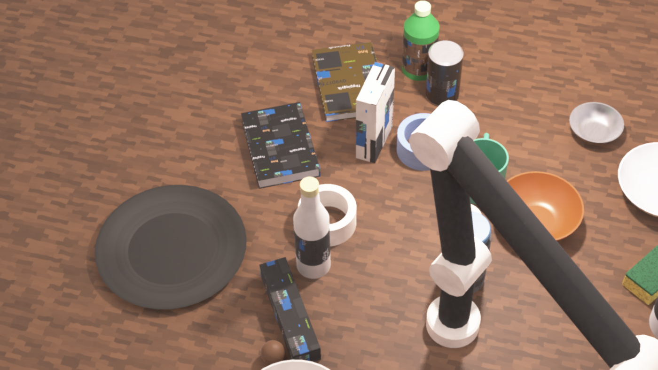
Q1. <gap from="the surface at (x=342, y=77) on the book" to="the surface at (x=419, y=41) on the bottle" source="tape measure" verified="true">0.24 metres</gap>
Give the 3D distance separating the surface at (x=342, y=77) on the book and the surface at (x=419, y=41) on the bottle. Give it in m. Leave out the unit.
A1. 0.24

